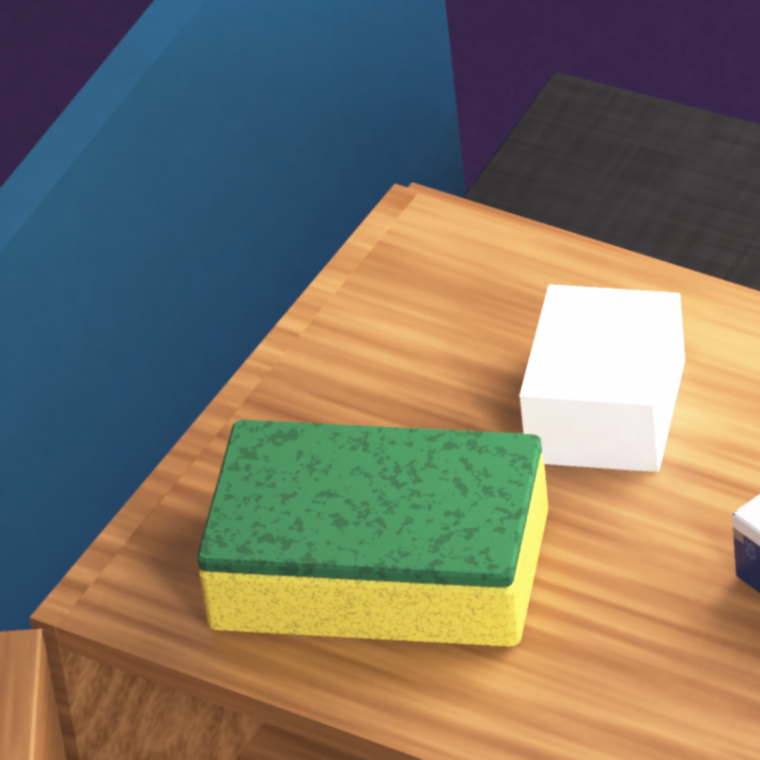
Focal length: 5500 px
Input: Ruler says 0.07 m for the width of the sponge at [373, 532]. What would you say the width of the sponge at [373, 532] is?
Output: 0.07 m
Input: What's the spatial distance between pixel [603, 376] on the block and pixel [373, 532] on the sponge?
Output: about 0.1 m
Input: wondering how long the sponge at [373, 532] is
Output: about 0.1 m
